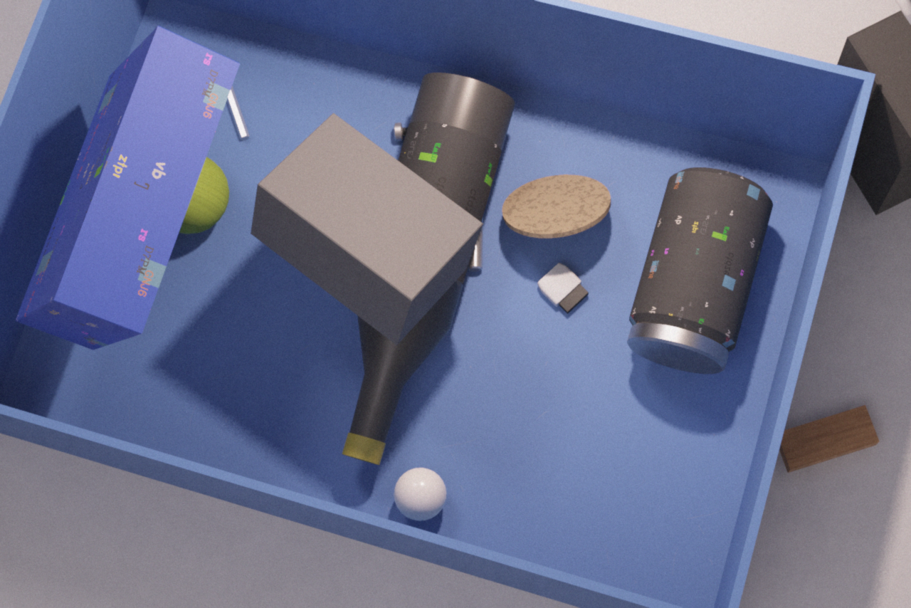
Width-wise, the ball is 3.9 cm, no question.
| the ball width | 3.9 cm |
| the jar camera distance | 117.5 cm |
